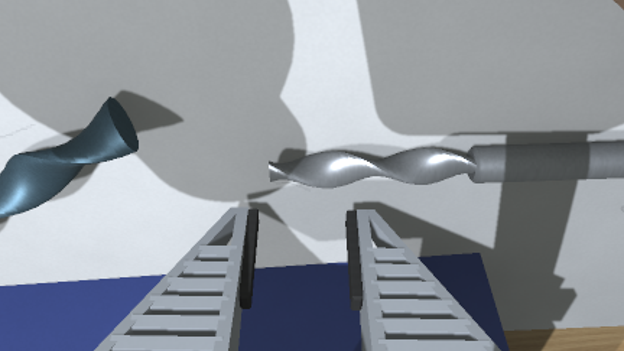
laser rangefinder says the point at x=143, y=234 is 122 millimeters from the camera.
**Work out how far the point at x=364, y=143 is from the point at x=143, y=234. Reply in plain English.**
Straight line: 52 millimeters.

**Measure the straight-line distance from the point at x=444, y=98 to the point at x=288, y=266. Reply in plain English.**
It comes to 57 millimeters.

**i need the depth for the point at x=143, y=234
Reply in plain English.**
It's 122 millimeters, as stated.

